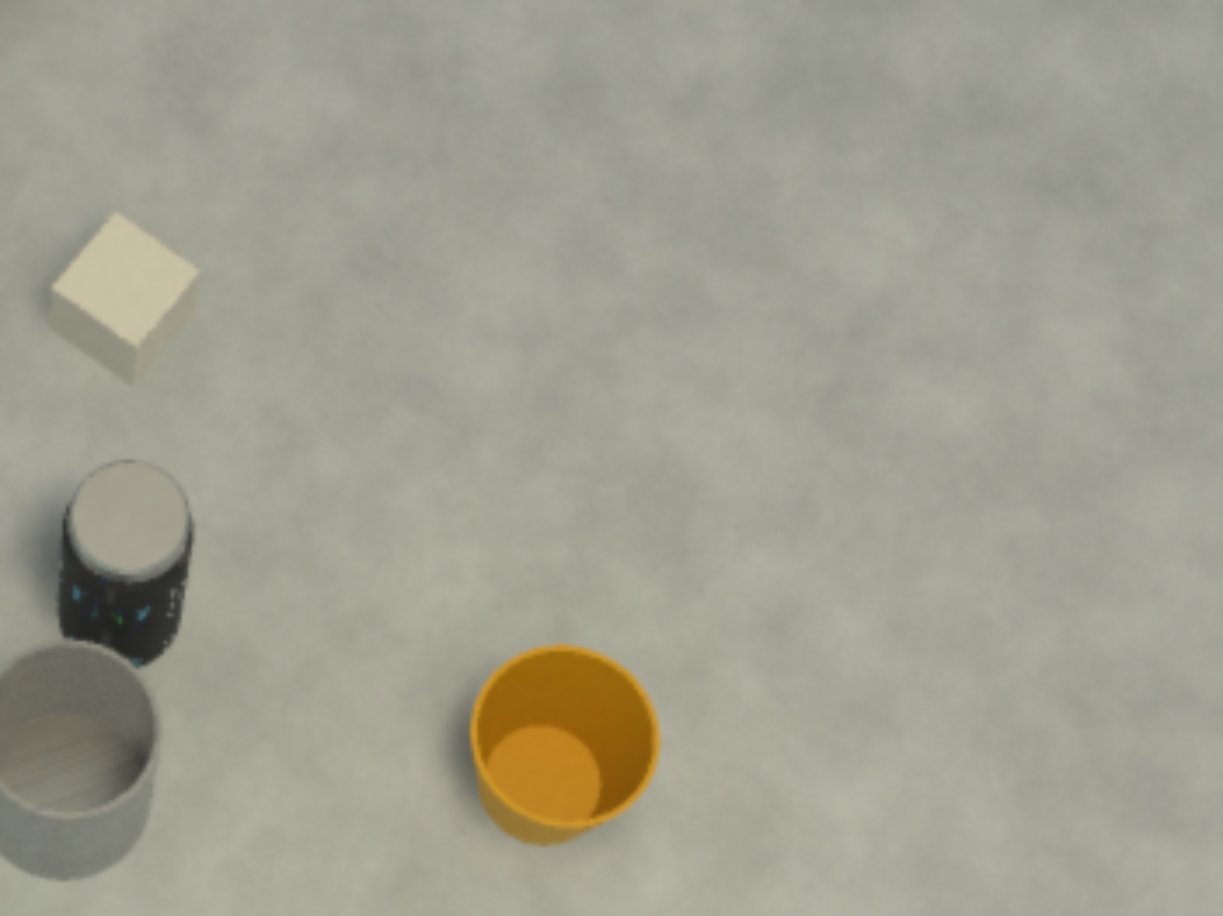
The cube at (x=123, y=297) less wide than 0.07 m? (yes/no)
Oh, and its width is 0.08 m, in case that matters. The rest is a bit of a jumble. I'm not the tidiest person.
No.
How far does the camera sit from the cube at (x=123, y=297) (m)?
About 2.47 m.
